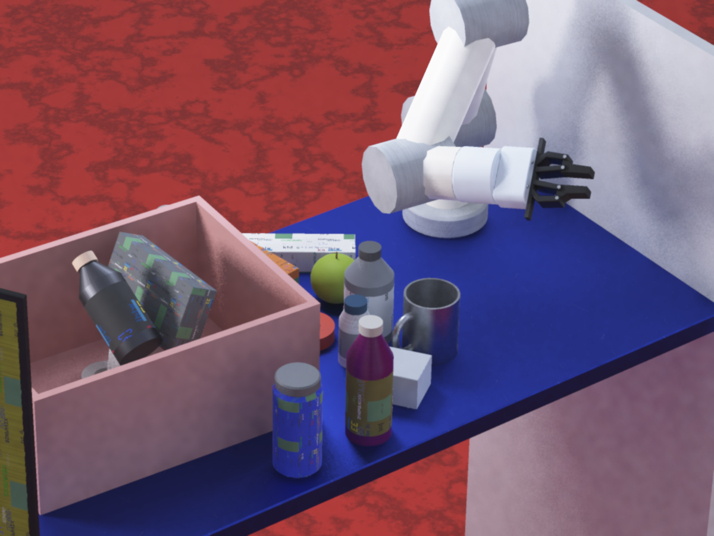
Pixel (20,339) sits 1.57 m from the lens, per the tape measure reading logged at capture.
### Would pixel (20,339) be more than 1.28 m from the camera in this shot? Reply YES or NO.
YES.

